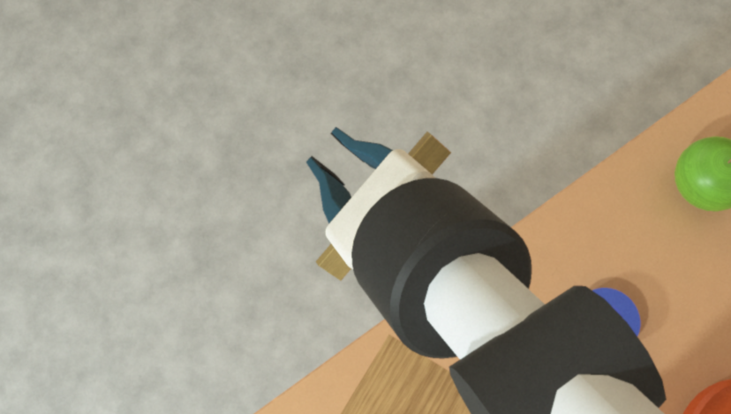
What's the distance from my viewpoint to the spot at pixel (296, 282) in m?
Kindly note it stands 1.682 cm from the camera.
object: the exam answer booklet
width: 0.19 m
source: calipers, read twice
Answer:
That 1.682 cm doesn't fit this picture. I'd estimate 1.682 m.
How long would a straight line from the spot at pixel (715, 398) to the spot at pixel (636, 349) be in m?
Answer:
0.529 m
